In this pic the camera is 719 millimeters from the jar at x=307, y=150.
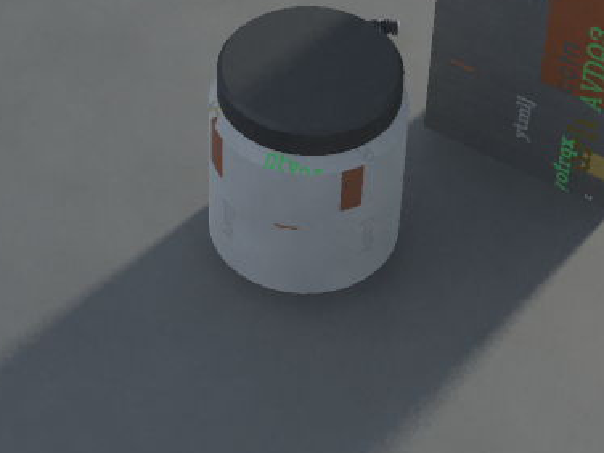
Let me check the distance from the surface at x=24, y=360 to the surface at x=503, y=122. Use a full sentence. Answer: Measured in 3D, the distance from the surface at x=24, y=360 to the surface at x=503, y=122 is 199 millimeters.
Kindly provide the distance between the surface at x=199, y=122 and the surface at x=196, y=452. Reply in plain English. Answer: Straight-line distance, the surface at x=199, y=122 to the surface at x=196, y=452: 157 millimeters.
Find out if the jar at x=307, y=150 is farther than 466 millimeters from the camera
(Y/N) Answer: Y.
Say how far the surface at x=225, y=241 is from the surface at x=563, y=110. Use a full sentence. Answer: In the real scene, the surface at x=225, y=241 and the surface at x=563, y=110 are separated by 131 millimeters, point to point.
